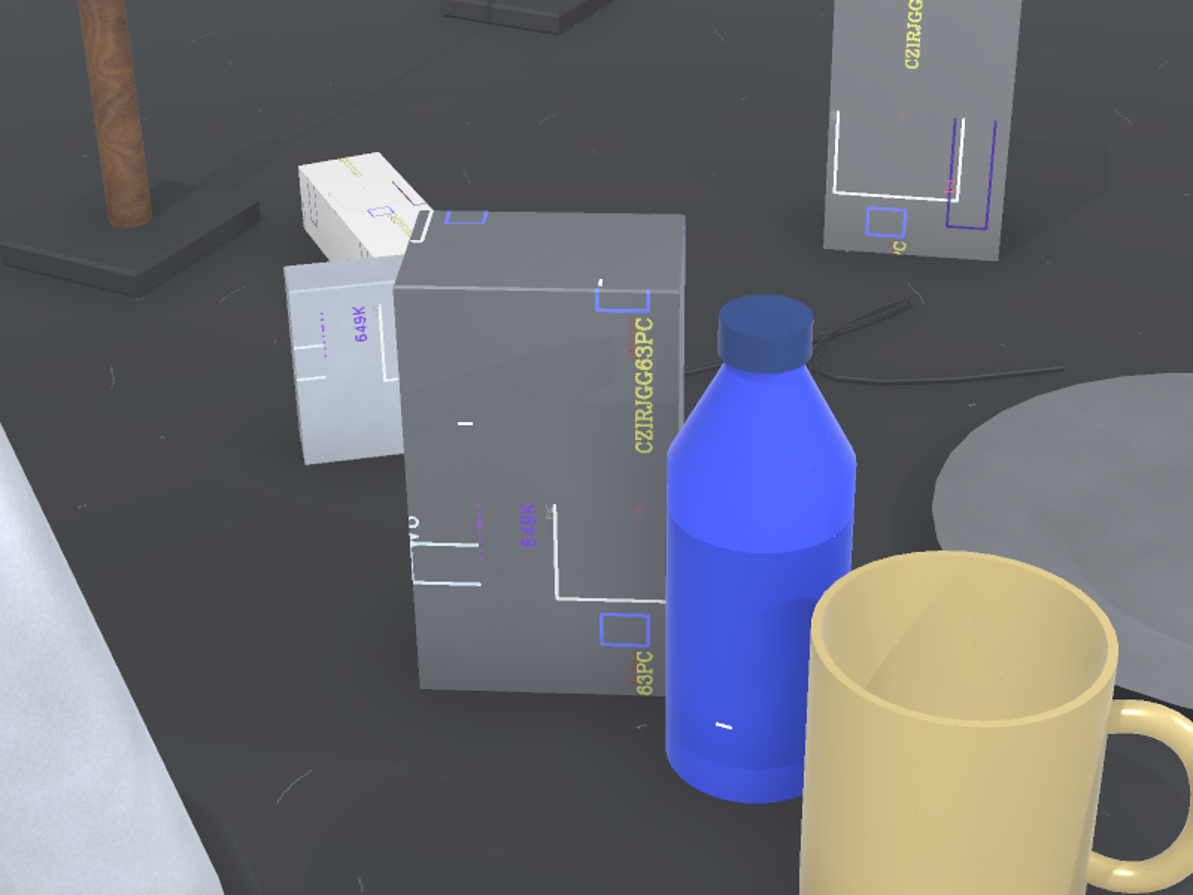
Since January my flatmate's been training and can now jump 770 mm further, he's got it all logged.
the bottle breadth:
60 mm
